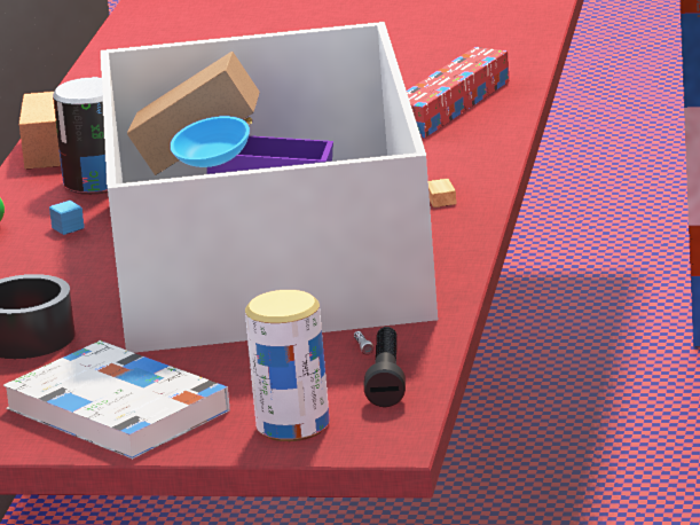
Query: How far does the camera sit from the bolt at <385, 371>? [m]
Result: ~2.85 meters
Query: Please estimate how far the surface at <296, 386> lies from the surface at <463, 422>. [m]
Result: ~1.5 meters
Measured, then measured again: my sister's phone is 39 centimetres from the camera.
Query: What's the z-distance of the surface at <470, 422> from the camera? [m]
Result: ~4.27 meters
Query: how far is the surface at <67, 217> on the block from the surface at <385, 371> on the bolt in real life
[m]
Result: ~0.58 meters
